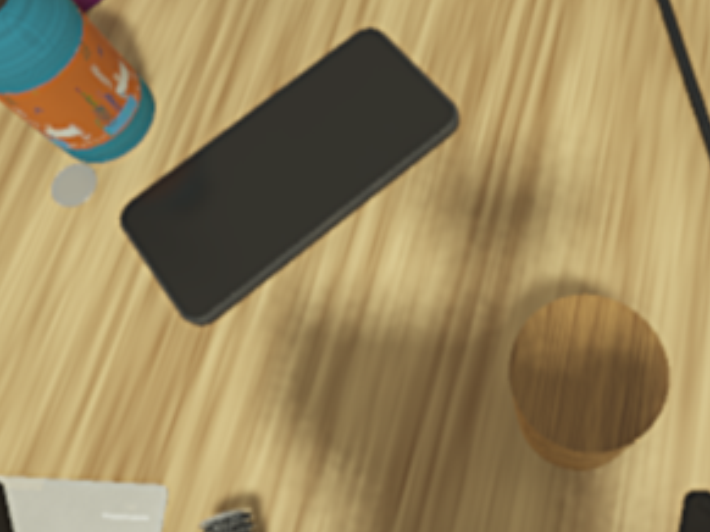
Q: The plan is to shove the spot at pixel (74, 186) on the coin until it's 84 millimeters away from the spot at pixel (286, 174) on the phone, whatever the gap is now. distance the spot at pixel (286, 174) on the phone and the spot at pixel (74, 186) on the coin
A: ~105 millimeters
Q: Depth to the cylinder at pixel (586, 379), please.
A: Close to 206 millimeters.
